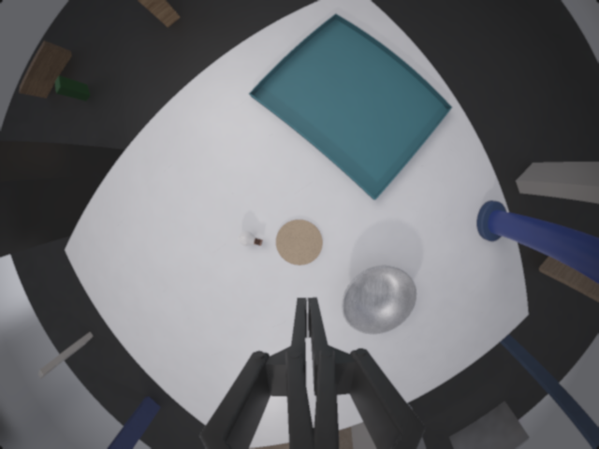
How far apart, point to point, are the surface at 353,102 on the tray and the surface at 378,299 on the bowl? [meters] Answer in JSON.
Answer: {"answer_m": 0.388}
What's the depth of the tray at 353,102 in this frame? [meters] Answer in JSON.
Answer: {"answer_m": 0.377}
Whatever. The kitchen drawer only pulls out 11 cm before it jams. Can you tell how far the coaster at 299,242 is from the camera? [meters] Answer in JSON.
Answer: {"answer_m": 0.428}
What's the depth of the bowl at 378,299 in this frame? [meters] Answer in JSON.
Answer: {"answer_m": 0.437}
